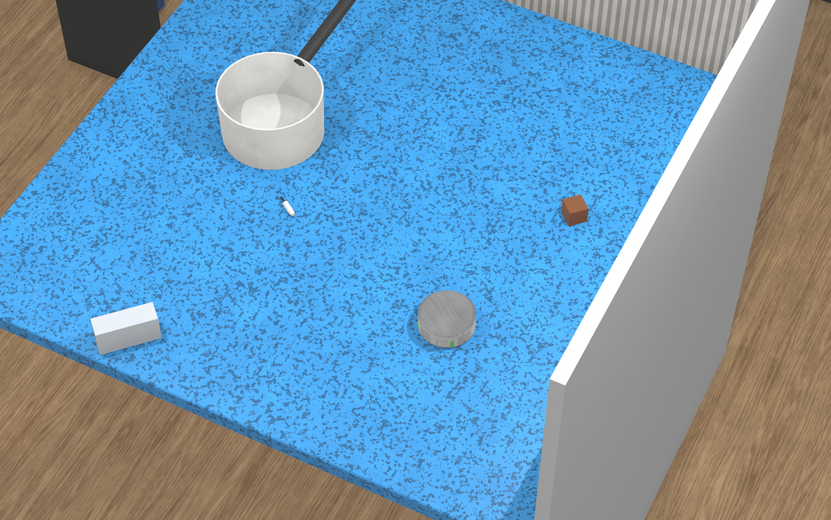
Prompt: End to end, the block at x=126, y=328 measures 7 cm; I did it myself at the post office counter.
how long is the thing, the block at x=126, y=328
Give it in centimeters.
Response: 7 cm

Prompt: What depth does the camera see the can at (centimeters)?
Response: 198 cm

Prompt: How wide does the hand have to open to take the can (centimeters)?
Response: 6 cm

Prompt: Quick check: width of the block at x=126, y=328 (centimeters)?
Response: 4 cm

